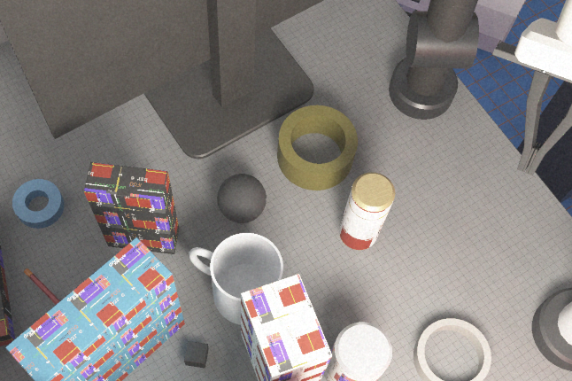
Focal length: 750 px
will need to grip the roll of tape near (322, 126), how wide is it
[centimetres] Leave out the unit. 10.7
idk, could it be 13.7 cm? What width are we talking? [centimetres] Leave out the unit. 10.7
